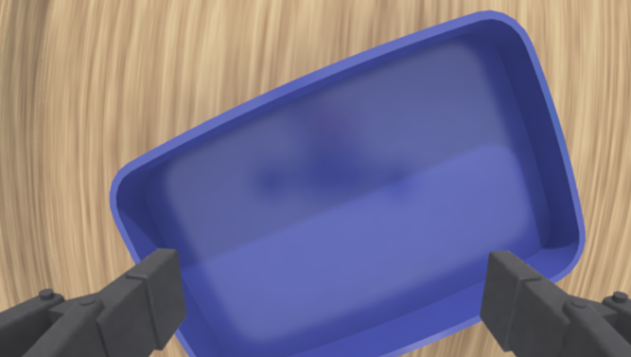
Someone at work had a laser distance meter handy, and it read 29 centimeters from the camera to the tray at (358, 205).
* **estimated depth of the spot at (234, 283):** 30.5 centimeters.
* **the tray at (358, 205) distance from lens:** 29 centimeters.
